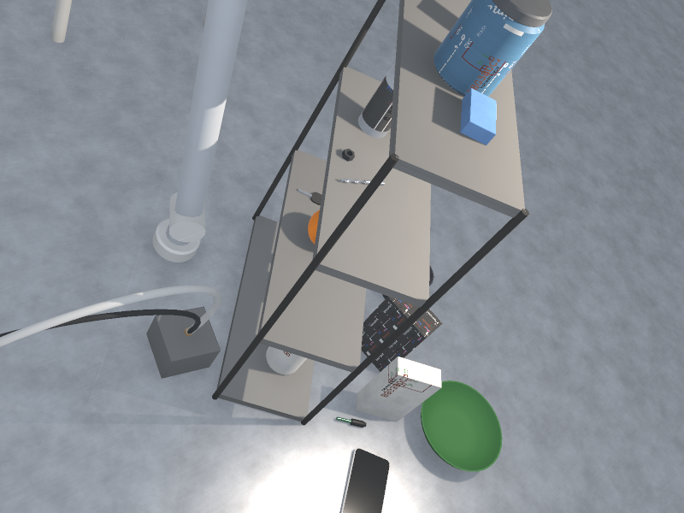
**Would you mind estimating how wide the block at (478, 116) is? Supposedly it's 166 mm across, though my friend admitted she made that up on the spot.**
I'd estimate 41 mm.

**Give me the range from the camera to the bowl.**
Close to 1417 mm.

